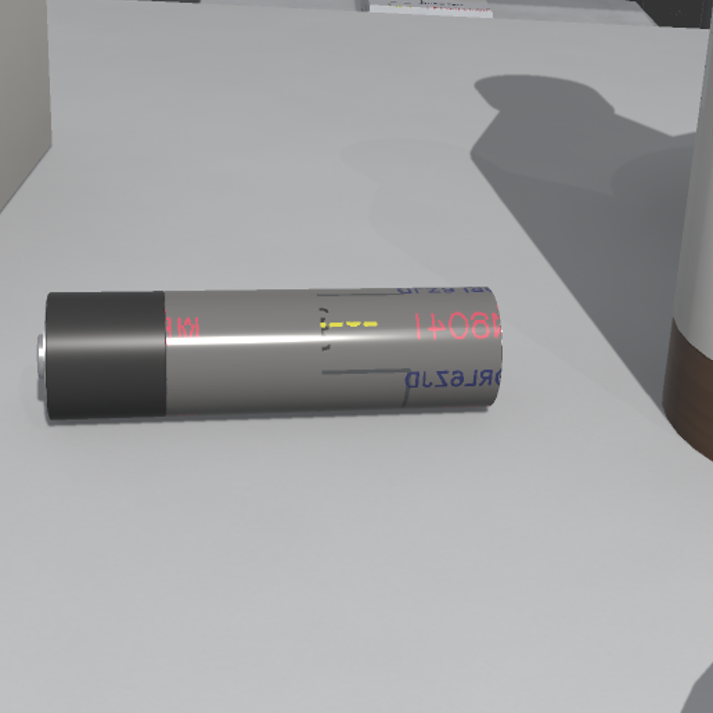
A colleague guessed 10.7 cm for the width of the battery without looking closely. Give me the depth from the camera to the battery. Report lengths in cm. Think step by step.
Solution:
Physical size ≈ 1.8 cm
Edges: (268, 290), (271, 413)
Apparent size = √((271 − 268)² + (413 − 290)²) = 123 px
Focal length ≈ 1450 px
Depth = focal length × physical size / apparent size = 1450 × 1.8 / 123 = 21.2 cm
